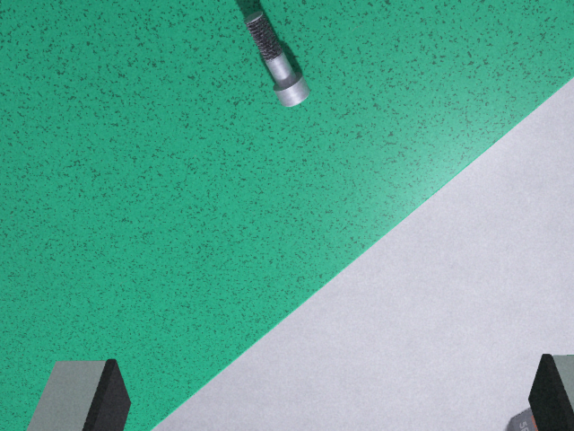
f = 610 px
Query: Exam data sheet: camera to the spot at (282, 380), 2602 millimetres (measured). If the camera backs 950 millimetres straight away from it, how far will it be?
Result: Going by the figure you gave, it's 3552 millimetres.
